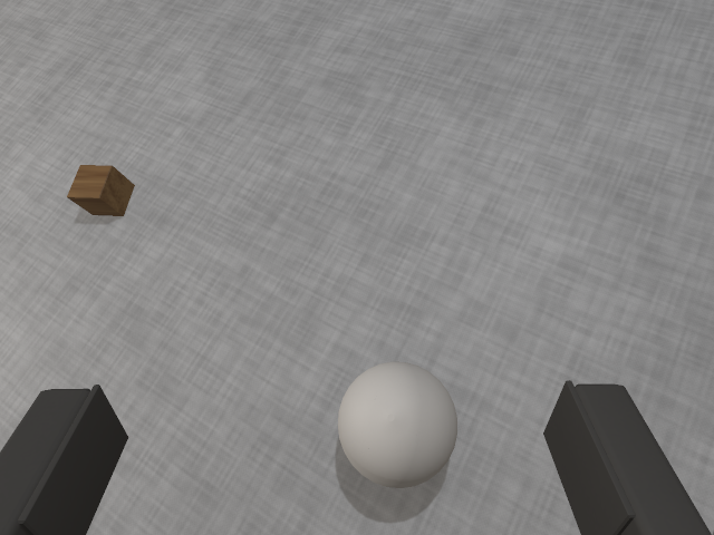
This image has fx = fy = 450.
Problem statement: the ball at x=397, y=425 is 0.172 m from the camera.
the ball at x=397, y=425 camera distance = 0.172 m.
